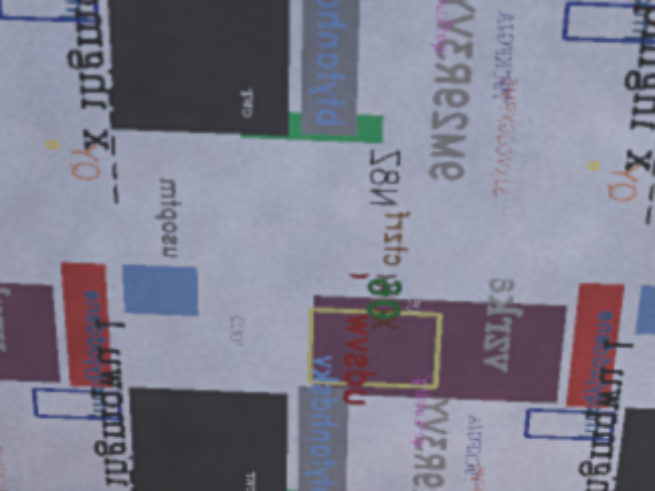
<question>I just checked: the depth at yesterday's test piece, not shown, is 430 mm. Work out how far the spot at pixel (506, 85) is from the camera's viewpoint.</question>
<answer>approx. 298 mm</answer>
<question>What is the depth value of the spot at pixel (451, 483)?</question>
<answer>approx. 342 mm</answer>
